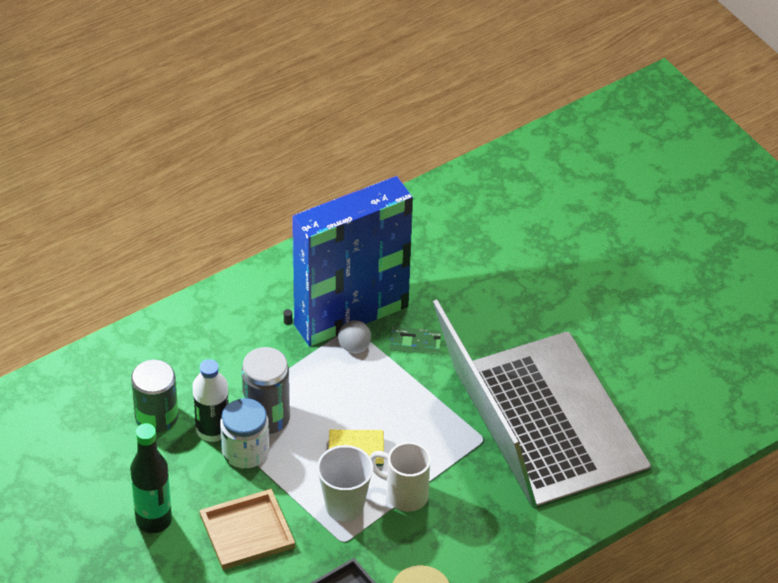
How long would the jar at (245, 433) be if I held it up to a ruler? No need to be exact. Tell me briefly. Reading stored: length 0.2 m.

0.2 m end to end.

